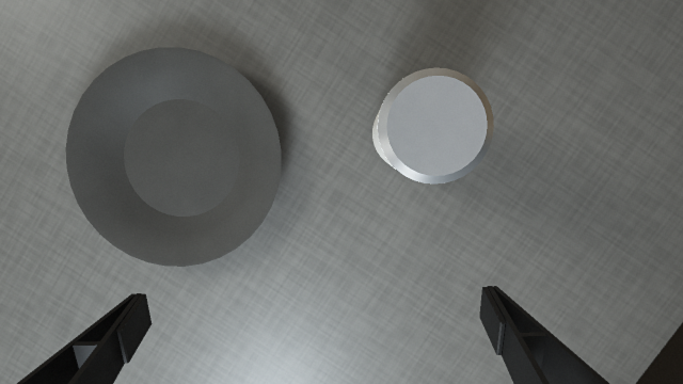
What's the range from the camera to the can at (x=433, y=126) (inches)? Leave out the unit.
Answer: 8.5
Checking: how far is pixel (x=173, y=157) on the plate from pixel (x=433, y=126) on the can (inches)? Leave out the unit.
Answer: 8.5
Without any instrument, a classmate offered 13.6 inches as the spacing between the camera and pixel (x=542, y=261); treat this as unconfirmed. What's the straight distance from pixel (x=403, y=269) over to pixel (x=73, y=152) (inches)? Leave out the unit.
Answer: 10
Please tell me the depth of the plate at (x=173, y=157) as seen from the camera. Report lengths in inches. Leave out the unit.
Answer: 14
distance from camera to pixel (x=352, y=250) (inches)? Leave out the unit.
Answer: 14.2
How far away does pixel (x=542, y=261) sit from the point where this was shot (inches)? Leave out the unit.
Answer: 13.9
